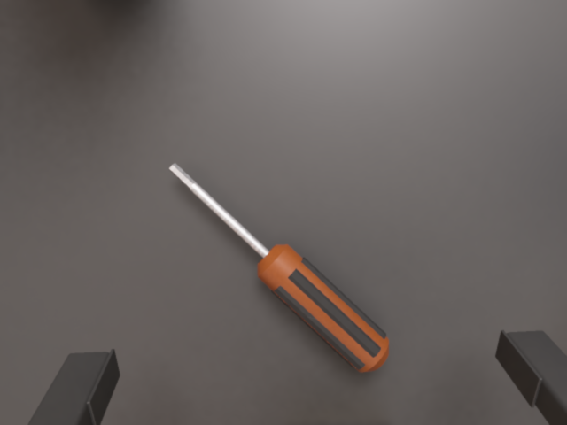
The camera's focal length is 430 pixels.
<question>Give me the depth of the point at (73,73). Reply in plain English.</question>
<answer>Depth: 15.8 centimetres.</answer>
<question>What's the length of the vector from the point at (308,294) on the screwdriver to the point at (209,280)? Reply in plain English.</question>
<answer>About 4.1 centimetres.</answer>
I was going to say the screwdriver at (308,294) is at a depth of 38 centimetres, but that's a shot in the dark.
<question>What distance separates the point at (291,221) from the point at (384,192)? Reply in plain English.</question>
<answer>That's roughly 3.5 centimetres.</answer>
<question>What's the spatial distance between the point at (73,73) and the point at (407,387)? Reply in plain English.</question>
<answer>About 16.8 centimetres.</answer>
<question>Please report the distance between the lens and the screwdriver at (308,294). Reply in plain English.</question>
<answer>It's about 14.2 centimetres away.</answer>
